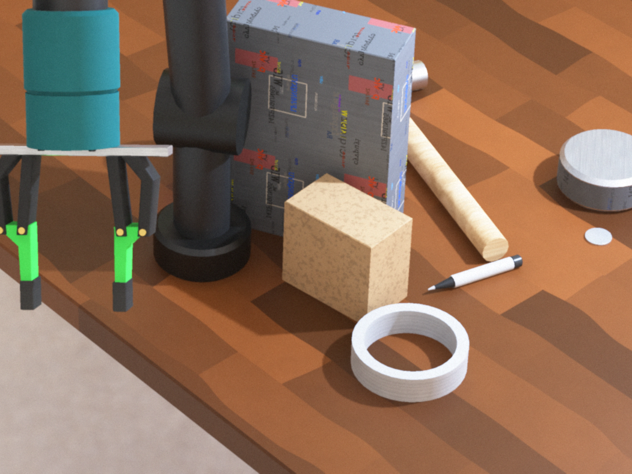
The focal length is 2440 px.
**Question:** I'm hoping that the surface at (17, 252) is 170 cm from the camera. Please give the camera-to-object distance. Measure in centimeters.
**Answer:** 209

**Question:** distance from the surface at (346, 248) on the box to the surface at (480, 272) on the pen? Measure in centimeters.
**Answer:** 14

